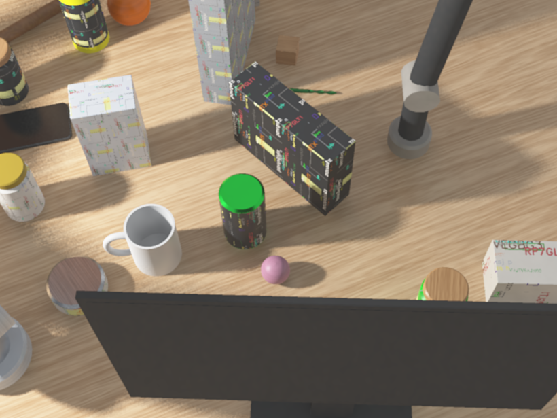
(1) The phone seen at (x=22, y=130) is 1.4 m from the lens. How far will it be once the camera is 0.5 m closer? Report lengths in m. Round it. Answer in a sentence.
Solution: Going by the figure you gave, it's 0.9 m.
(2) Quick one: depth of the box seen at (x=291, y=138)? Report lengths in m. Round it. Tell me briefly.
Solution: Depth: 1.22 m.
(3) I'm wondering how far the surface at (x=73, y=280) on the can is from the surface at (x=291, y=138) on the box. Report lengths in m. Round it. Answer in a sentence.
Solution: It comes to 0.38 m.
